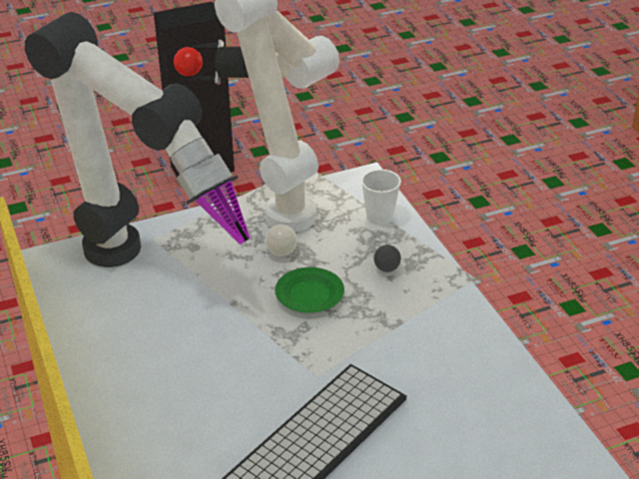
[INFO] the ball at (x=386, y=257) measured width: 0.05 m
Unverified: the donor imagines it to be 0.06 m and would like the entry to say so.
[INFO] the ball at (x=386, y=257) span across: 0.05 m
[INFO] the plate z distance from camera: 2.25 m
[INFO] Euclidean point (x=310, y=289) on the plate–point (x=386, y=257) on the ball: 0.17 m
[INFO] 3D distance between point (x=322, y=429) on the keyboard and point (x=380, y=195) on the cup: 0.61 m
